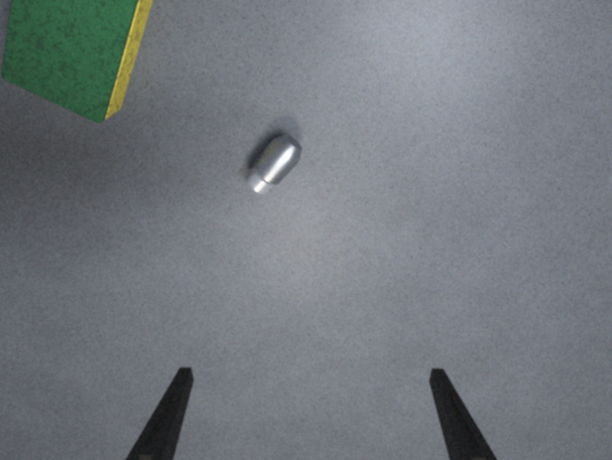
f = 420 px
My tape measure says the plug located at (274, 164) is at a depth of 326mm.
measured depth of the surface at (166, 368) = 485mm
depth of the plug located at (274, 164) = 326mm
